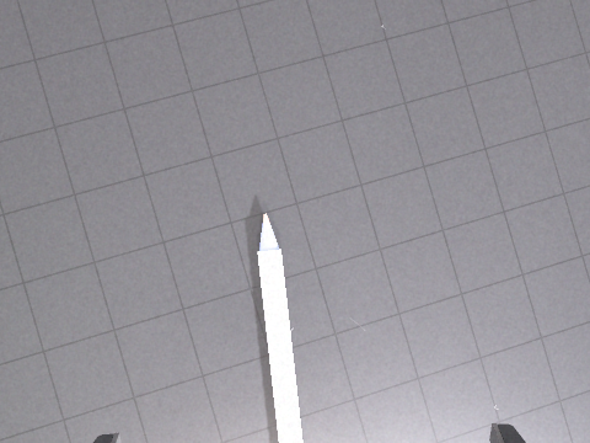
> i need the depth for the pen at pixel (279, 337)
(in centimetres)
I'd say 25.3 centimeters.
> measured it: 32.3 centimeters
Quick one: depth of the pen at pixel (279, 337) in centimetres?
From what you told me, 32.3 centimeters.
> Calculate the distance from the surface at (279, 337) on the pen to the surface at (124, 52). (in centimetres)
It comes to 18.1 centimeters.
